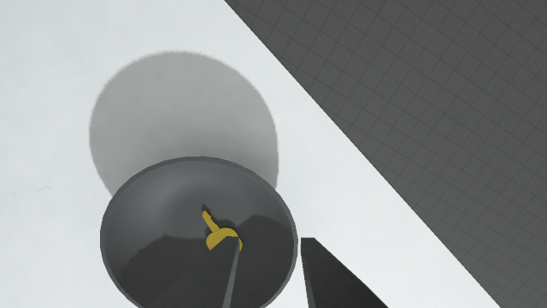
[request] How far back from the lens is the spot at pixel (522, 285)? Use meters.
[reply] 0.258 m.
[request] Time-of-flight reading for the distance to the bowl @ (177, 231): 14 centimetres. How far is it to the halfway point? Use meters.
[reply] 0.07 m.
